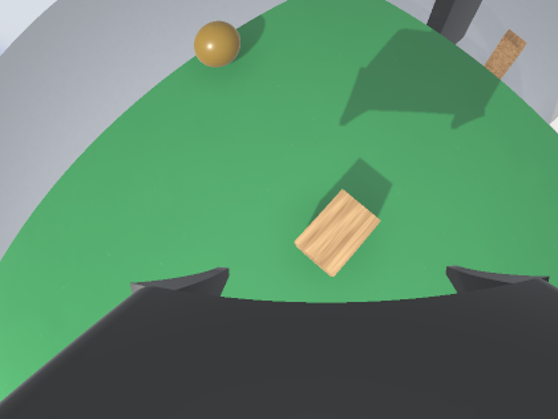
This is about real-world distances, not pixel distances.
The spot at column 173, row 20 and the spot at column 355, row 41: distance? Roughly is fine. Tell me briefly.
It comes to 77 inches.
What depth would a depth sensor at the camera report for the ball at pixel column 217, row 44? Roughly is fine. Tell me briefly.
Roughly 10 inches.
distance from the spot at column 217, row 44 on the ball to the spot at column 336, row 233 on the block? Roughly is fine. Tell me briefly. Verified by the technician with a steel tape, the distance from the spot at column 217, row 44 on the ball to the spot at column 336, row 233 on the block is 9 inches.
Straight line: 9 inches.
